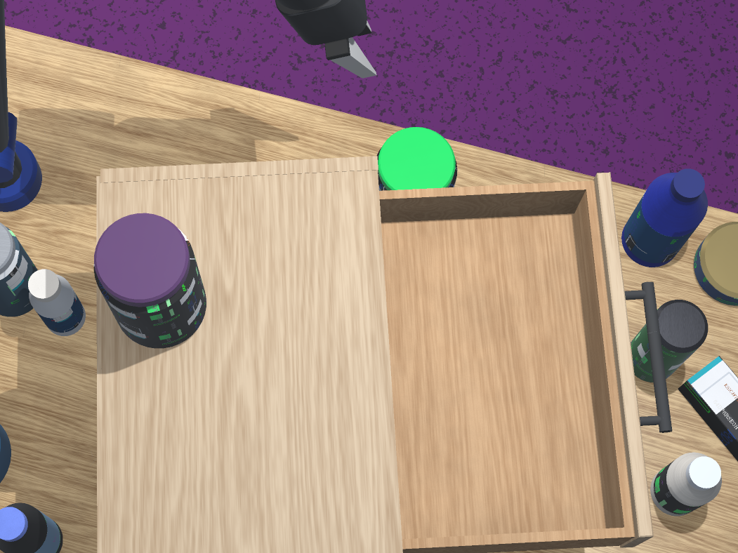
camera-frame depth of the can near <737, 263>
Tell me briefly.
Looks like 146.9 centimeters.
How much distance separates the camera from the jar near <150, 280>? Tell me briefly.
103.6 centimeters from the camera.
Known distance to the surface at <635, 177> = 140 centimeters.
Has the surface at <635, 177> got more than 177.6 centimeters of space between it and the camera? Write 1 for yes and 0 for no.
0
